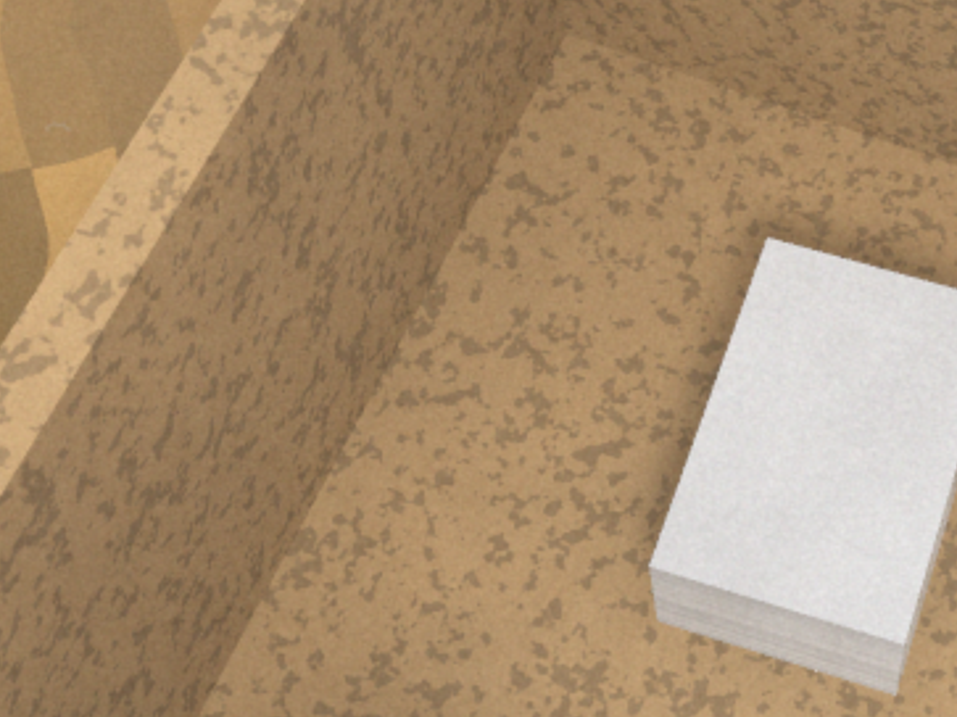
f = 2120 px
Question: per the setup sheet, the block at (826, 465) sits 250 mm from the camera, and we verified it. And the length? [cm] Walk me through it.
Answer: Distance from the camera ≈ 25.0 cm (as stated)
Opposite edges: (766, 651), (879, 269)
Apparent size = √((879 − 766)² + (651 − 269)²) = 398 px
True size = distance from the camera × apparent size ÷ focal length = 25.0 × 398 ÷ 2120 = 4.7 cm
